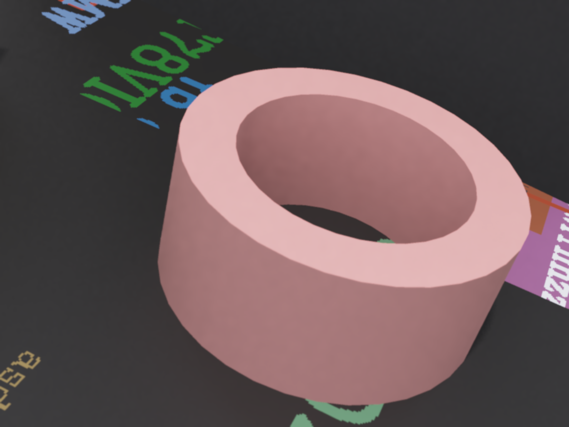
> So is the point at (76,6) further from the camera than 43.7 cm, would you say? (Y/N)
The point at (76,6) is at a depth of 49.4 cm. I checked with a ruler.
Y.
